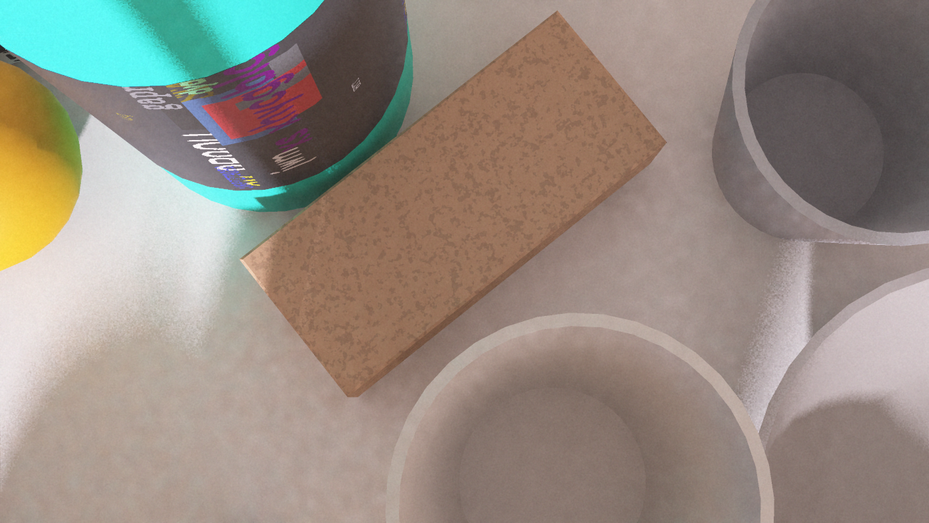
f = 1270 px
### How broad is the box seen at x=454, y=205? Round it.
~0.05m

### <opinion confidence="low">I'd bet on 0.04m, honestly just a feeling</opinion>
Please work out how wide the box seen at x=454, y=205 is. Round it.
~0.05m

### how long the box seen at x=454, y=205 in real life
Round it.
~0.11m

